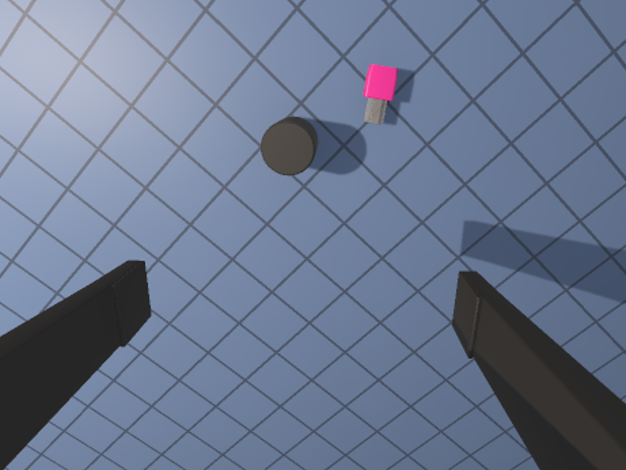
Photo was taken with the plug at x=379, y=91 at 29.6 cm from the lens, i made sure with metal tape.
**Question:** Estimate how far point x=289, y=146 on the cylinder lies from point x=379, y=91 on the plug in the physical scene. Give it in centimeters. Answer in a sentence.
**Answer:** I get 8.9 cm.

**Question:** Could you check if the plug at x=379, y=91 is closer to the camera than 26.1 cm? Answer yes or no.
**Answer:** no

